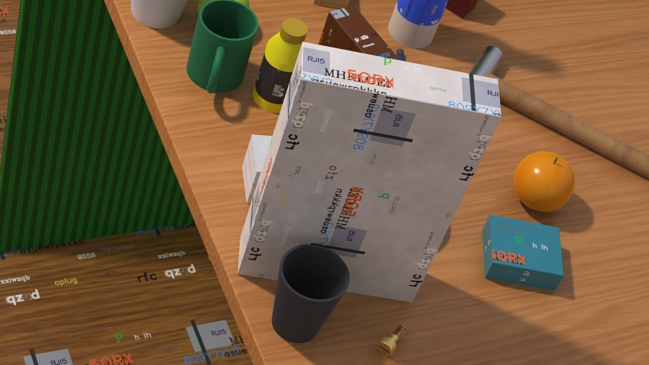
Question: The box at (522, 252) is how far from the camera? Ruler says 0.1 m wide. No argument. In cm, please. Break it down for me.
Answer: Real size = 10.0 cm, as given
Opposite edges: (483, 245), (562, 259)
Size in the image = √((562 − 483)² + (259 − 245)²) = 80 px
Focal length ≈ 1470 px
Distance = focal length × real size ÷ size in the image = 1470 × 10.0 ÷ 80 = 183.8 cm
